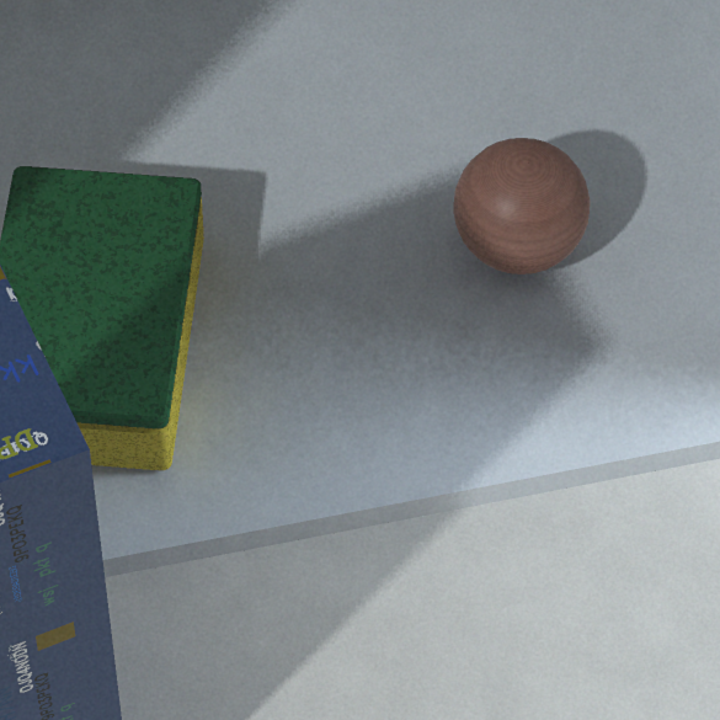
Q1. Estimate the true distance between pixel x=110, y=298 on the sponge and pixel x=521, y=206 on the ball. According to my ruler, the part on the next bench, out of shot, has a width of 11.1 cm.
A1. around 12.9 cm

